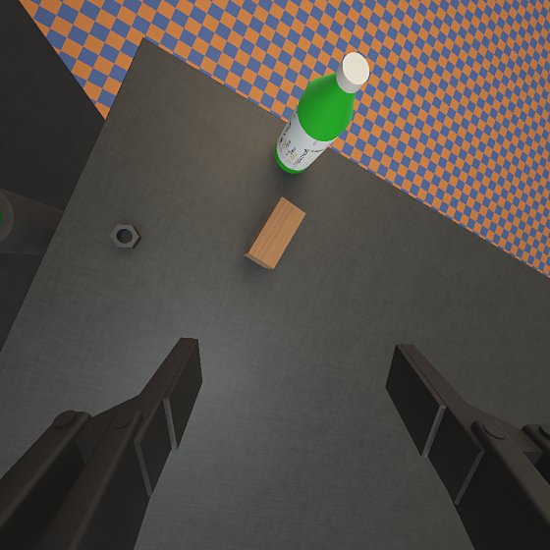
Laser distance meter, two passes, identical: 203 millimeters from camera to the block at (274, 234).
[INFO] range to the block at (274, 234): 203 millimeters
